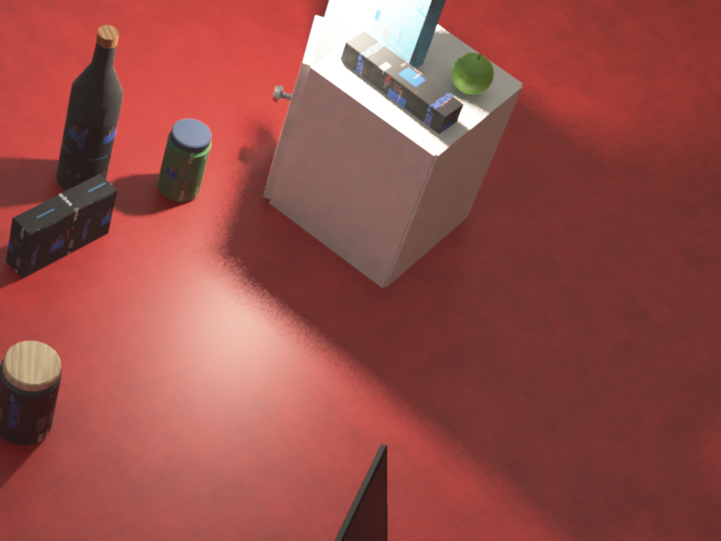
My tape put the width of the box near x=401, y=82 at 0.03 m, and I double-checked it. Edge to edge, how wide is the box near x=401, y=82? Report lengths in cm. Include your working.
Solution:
Real size ≈ 3.0 cm (as stated)
There's nothing to calculate: the width is 3.0 cm.
